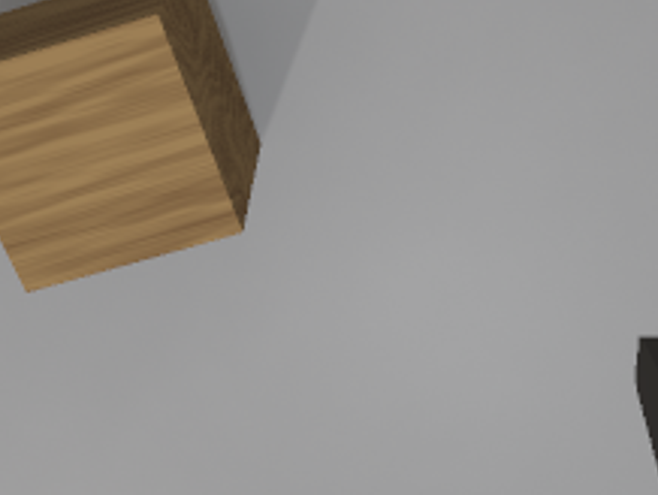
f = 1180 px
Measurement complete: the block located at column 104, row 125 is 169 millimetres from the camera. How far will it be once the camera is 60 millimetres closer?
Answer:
109 millimetres
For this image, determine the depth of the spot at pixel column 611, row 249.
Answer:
about 215 millimetres
